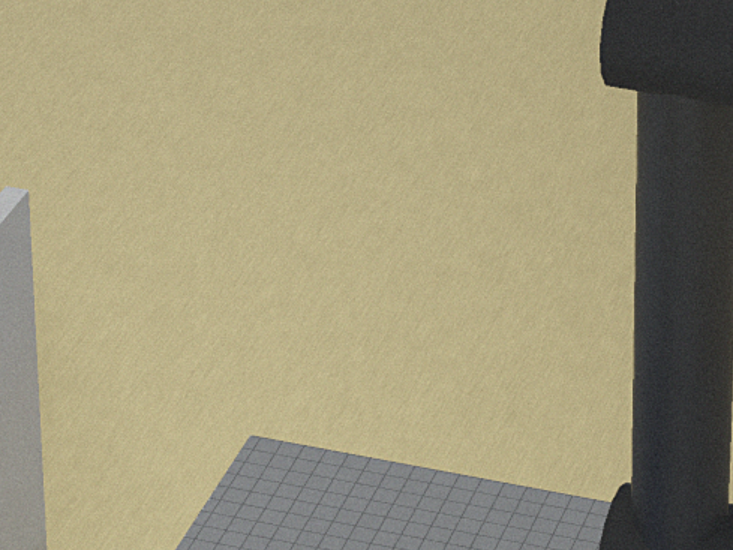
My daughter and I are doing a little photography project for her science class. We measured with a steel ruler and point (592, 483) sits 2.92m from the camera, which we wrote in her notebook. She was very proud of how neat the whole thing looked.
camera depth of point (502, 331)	3.12m
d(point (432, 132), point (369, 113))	0.07m
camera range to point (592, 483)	2.92m
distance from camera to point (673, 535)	1.84m
